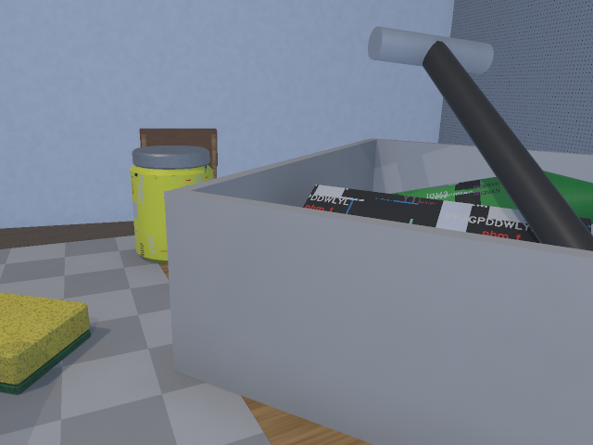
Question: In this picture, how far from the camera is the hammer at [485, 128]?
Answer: ~313mm

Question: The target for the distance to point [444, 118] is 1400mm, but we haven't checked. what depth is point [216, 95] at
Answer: ~3648mm

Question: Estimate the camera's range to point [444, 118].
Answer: ~4305mm

